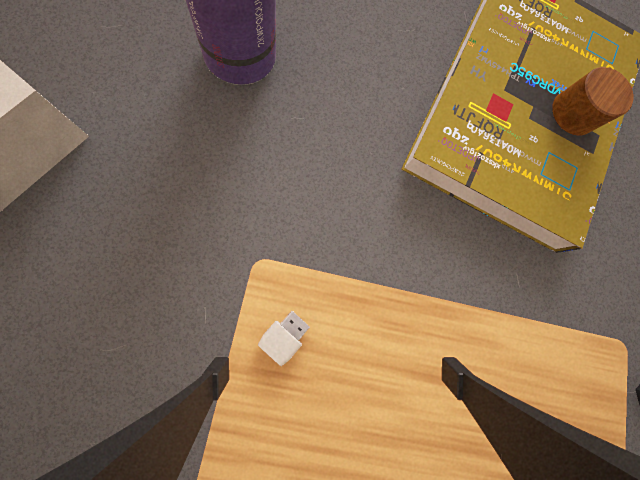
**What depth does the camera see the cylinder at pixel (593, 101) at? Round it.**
Estimated at 22 cm.

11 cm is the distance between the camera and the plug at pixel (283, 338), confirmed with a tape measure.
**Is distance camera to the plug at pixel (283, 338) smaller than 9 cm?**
No.

